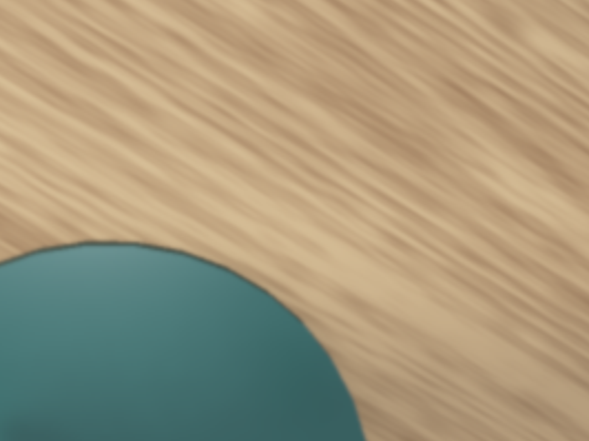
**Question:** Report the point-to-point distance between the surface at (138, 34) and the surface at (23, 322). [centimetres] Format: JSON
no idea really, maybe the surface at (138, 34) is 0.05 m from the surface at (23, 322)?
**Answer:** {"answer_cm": 5.7}

